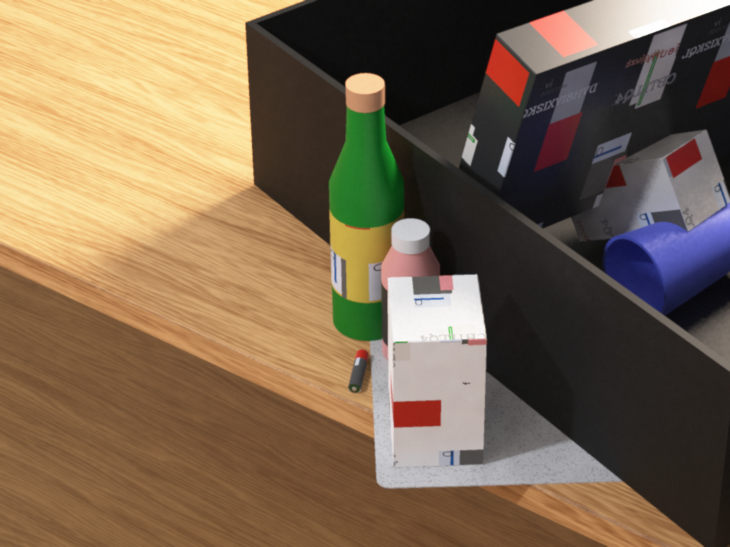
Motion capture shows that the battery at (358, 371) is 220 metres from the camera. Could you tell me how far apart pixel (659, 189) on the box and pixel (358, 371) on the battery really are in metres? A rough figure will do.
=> 0.3 metres
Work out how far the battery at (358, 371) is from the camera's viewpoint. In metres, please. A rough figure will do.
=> 220 metres can't be right. It looks like about 1.7 metres.
